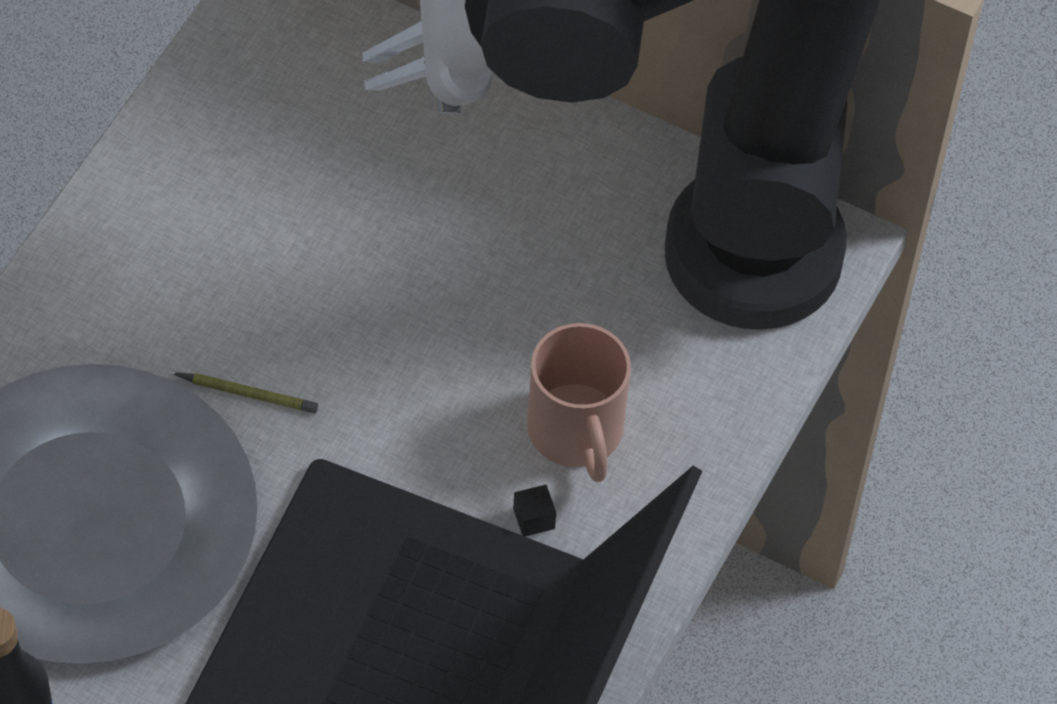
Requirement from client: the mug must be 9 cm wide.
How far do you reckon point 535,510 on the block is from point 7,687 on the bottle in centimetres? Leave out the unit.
46
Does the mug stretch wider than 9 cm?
Nope.
